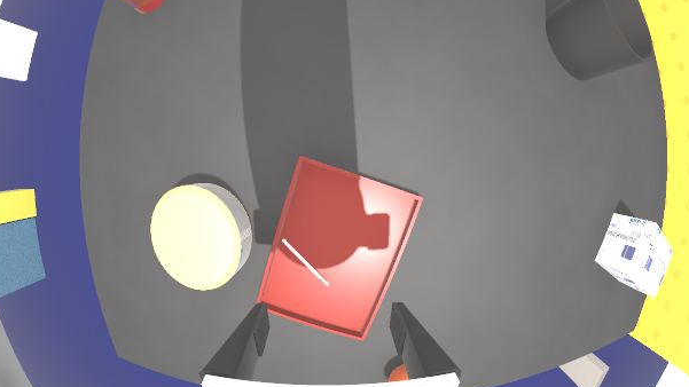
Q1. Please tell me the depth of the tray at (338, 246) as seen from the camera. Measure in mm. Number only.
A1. 216

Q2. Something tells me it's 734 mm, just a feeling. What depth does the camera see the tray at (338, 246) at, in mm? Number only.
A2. 216

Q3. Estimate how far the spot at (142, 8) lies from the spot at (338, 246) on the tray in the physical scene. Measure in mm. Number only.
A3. 313

